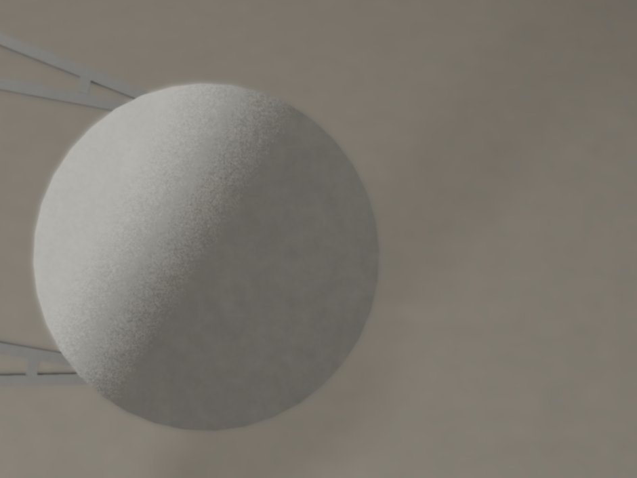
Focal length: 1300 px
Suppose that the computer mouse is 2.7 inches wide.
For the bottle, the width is 2.3 inches.
